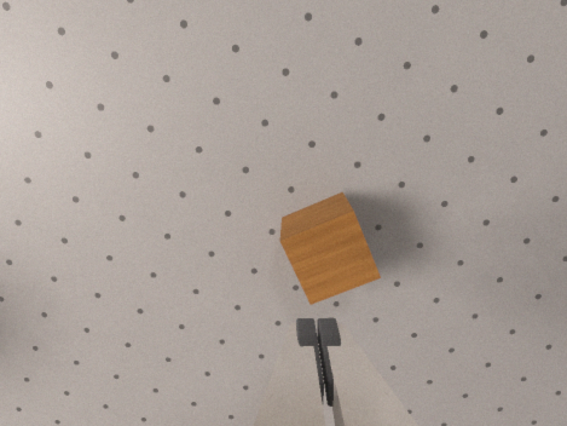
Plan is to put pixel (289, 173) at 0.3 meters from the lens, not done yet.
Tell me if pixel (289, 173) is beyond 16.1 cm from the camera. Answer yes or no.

yes

